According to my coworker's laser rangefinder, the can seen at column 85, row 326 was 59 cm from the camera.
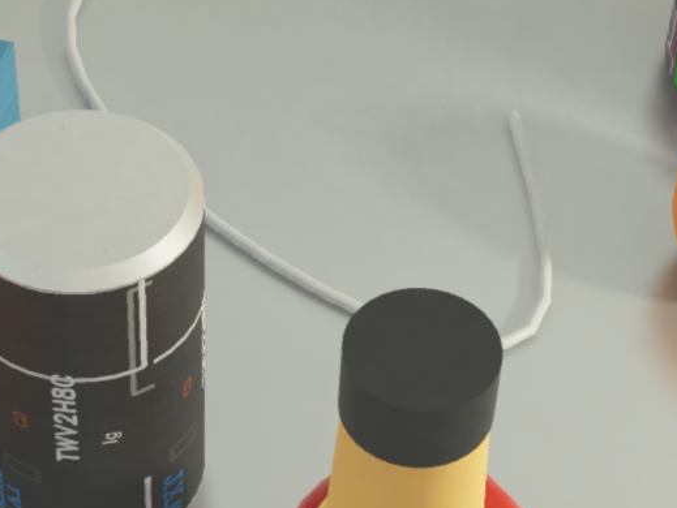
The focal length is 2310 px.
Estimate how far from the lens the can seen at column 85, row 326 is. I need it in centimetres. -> 59
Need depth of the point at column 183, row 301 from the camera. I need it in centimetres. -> 60.6
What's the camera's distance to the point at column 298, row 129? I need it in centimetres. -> 79
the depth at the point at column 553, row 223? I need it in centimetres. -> 76.5
